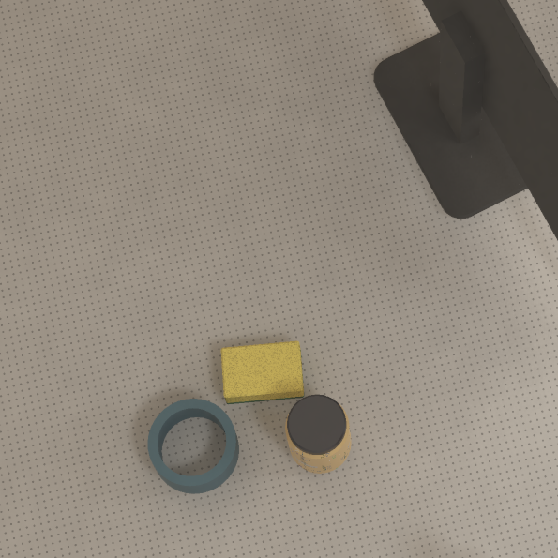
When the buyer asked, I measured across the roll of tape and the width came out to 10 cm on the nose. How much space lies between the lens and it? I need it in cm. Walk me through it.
Actual size = 10.0 cm (your figure)
Edge pixels: (154, 466), (232, 426)
Apparent size = √((232 − 154)² + (466 − 426)²) = 88 px
Focal length ≈ 2340 px
Depth = focal length × actual size / apparent size = 2340 × 10.0 / 88 = 265.9 cm
